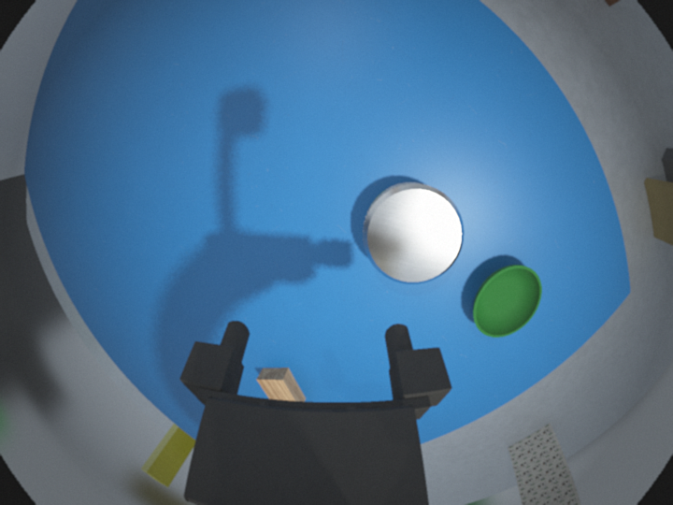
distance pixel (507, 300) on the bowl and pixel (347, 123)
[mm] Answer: They're about 245 millimetres apart.
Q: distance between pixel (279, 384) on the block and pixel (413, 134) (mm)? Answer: I get 329 millimetres.
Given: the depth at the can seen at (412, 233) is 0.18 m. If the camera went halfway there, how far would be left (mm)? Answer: That comes to 90 millimetres.
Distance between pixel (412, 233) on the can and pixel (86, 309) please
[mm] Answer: It comes to 815 millimetres.
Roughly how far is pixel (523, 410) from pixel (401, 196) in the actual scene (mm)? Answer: It comes to 1932 millimetres.
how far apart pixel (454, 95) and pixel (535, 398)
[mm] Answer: I get 1893 millimetres.
